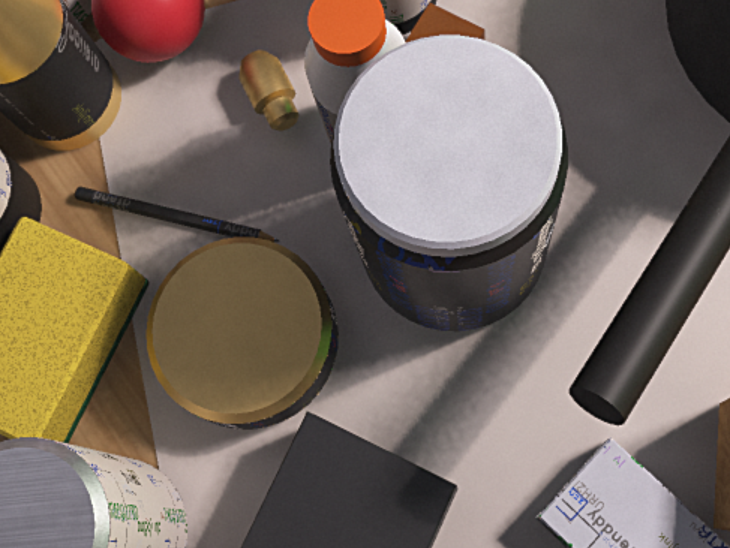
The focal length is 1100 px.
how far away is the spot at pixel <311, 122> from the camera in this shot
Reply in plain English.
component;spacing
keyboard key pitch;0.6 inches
It's 21.7 inches away.
